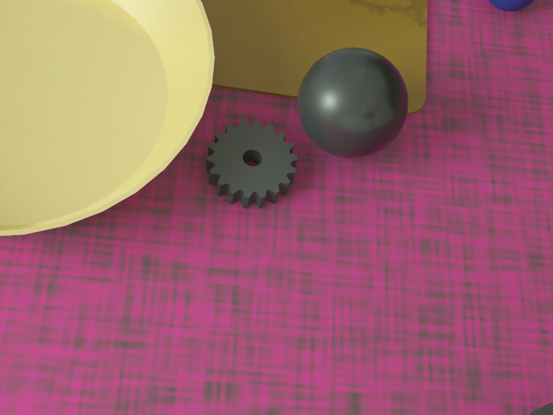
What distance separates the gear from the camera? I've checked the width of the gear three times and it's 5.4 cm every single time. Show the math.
Real span ≈ 5.4 cm (given)
Edges: (206, 164), (295, 164)
Apparent span = 295 - 206 = 89 px
Focal length ≈ 900 px
Distance = focal length × real span / apparent span = 900 × 5.4 / 89 = 54.6 cm
